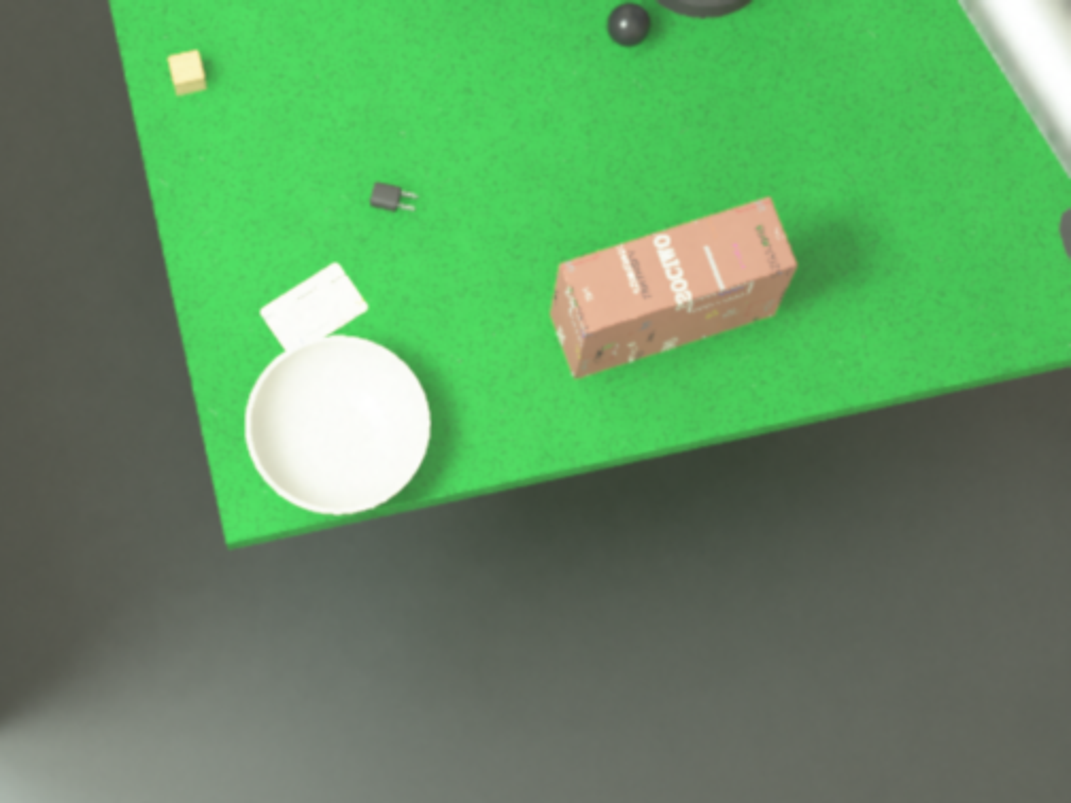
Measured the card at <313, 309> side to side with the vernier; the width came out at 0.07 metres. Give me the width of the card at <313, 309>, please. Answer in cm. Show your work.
Physical size = 7.0 cm (your figure)
There's nothing to calculate: the width is 7.0 cm.
